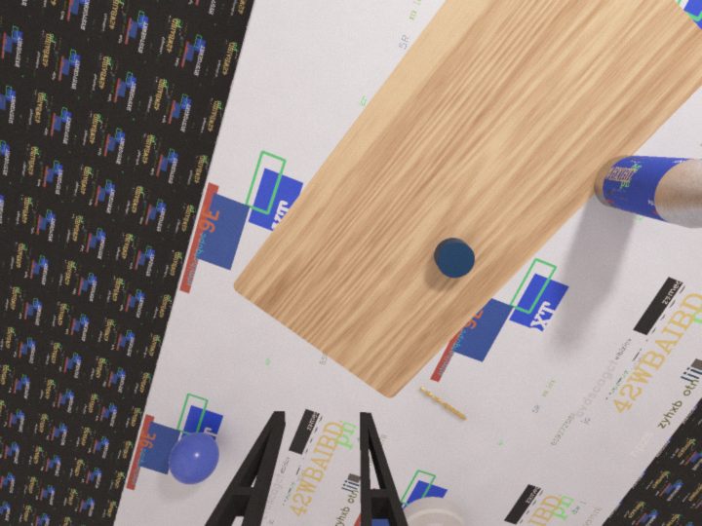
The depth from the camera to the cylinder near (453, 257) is 39.8 cm.
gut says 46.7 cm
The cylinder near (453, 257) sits 39.8 cm from the camera.
